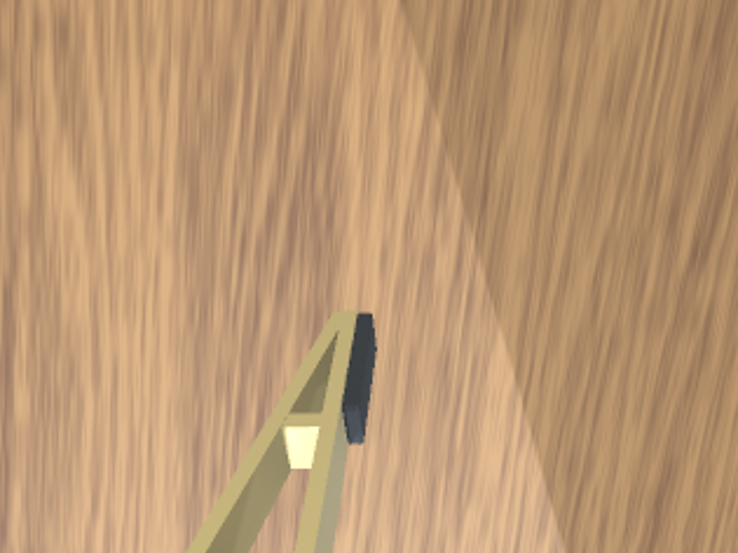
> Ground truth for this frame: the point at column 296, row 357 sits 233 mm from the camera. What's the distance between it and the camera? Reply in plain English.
It's 233 mm, as stated.
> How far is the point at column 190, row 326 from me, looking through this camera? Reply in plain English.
The camera is 231 mm from the point at column 190, row 326.
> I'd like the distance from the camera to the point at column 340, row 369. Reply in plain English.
Depth: 117 mm.
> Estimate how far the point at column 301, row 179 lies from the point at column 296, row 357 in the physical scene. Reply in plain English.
I get 46 mm.
